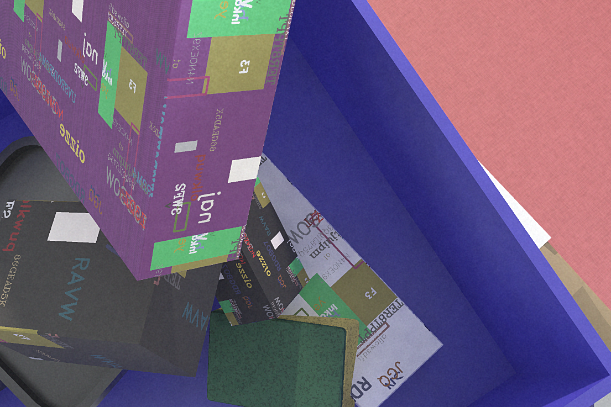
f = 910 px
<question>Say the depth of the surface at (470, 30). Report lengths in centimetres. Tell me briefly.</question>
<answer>Estimated at 158.4 cm.</answer>
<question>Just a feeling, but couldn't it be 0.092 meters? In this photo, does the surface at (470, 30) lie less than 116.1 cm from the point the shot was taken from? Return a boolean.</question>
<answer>false</answer>
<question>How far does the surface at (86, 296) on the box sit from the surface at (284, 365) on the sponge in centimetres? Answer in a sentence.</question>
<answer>I get 16.4 cm.</answer>
